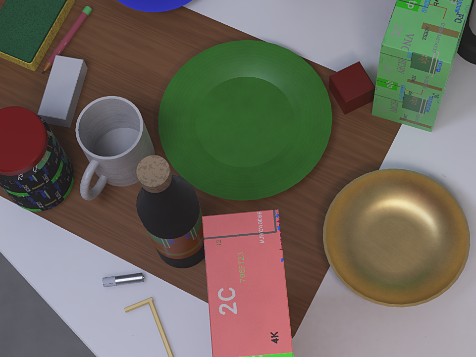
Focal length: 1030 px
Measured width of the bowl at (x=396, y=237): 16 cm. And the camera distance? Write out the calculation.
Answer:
Real span ~ 16.0 cm, as given
Edges: (323, 237), (469, 237)
Span in the image = 469 - 323 = 146 px
Distance = focal length * real span / span in the image = 1030 * 16.0 / 146 = 112.9 cm
